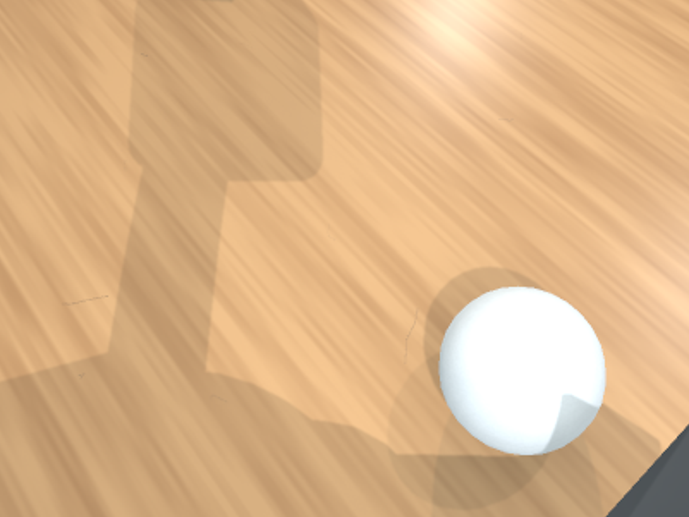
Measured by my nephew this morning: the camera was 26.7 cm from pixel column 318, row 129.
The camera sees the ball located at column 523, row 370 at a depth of 17 cm.
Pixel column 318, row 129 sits 26.7 cm from the camera.
